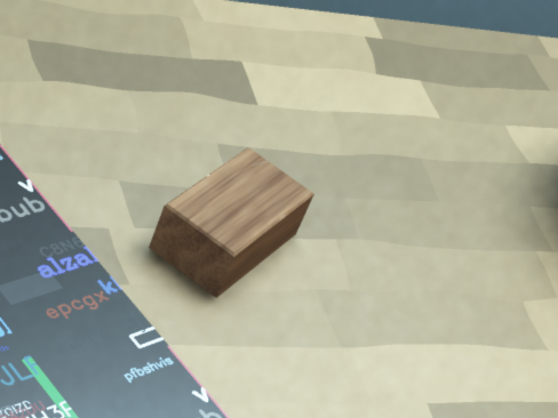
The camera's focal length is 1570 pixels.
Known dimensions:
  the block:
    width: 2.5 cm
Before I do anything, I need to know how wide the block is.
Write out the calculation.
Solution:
Physical span = 2.5 cm (given)
There's nothing to calculate: the width is 2.5 cm.
